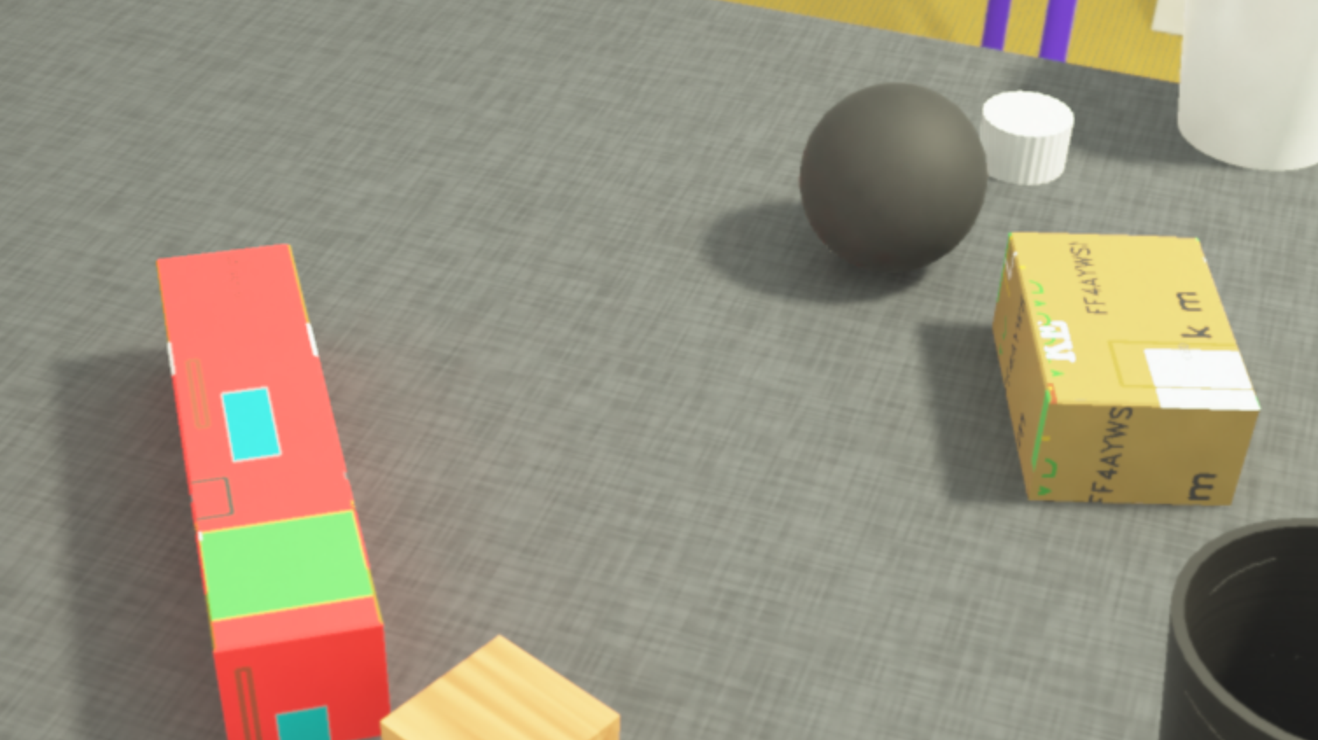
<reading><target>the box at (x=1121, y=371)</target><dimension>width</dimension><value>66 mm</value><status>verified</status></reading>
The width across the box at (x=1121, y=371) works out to 66 mm.
